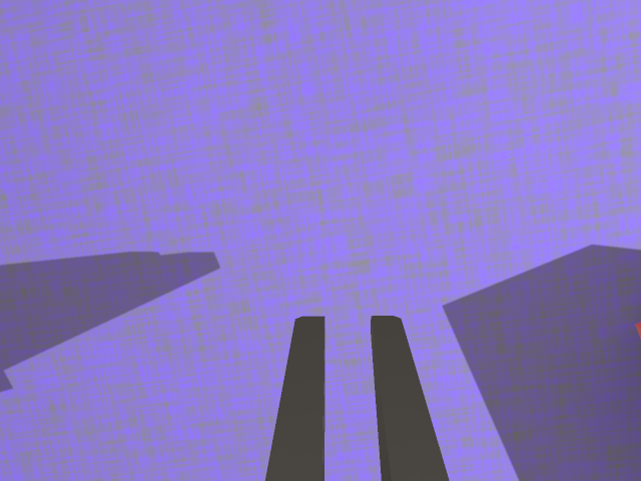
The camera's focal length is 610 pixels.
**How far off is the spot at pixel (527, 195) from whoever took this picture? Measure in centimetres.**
About 17.5 cm.

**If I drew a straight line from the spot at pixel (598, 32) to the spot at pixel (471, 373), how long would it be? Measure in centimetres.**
About 10.2 cm.

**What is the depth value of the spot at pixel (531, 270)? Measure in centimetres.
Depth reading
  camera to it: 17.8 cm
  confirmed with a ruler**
17.8 cm.

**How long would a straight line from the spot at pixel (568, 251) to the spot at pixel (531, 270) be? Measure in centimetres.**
About 1.2 cm.

